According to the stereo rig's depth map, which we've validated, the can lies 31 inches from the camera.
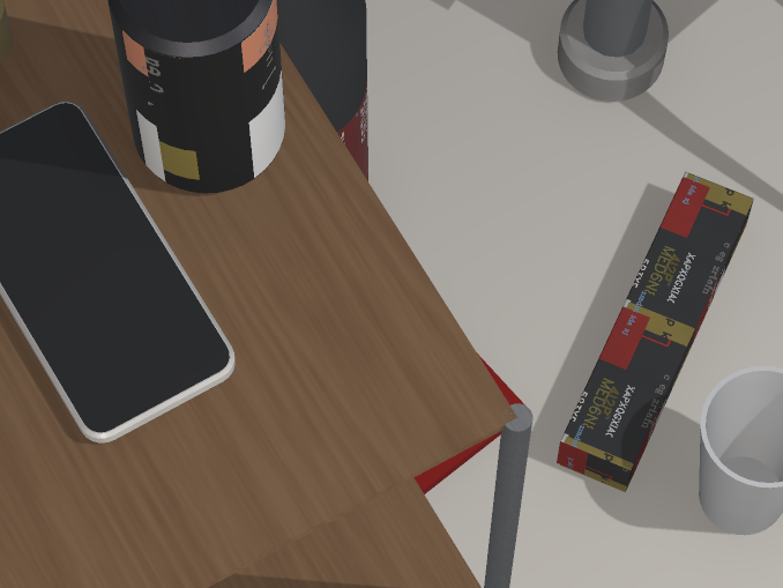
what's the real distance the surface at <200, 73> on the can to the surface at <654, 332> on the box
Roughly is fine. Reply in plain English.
Straight line: 19 inches.
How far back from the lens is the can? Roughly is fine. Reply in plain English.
It's 31 inches.
